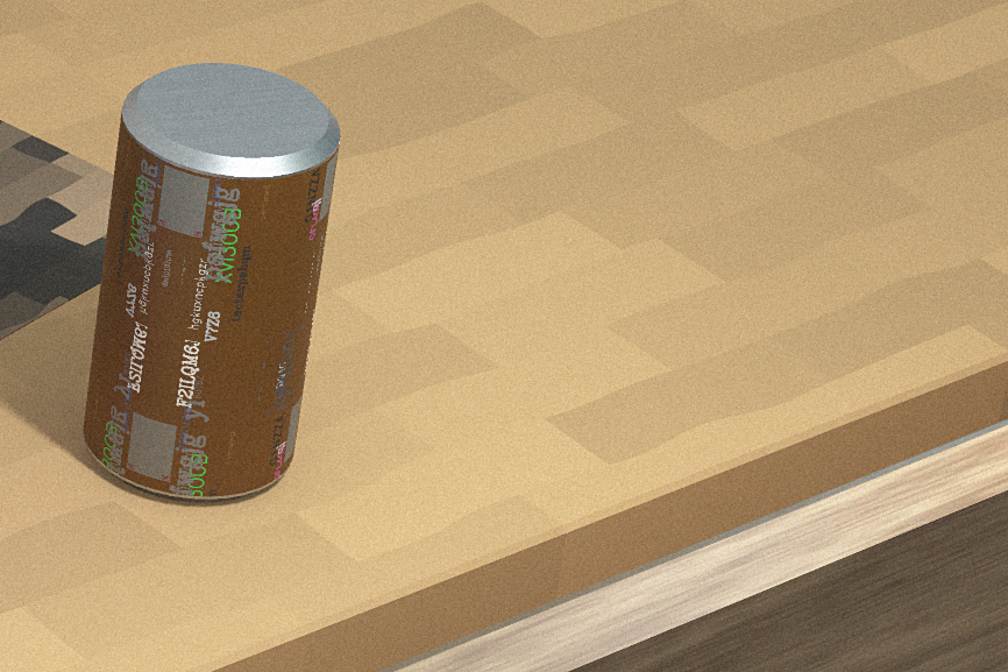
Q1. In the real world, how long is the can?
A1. Around 13 centimetres.

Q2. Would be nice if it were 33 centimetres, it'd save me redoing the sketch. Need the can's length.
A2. Around 13 centimetres.

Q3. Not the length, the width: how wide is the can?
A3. Around 7 centimetres.

